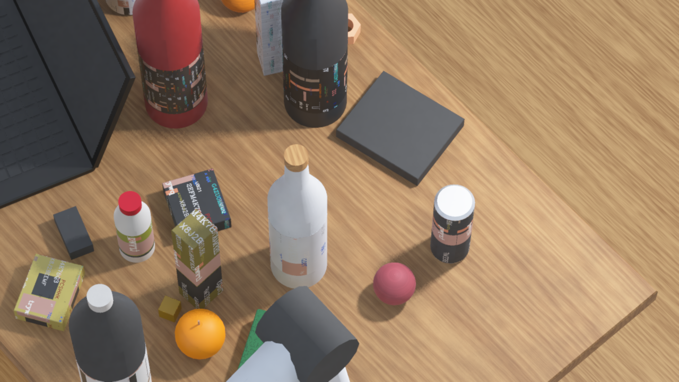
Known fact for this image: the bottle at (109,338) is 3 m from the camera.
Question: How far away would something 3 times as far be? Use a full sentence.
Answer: Going by the figure you gave, it's 9 m.

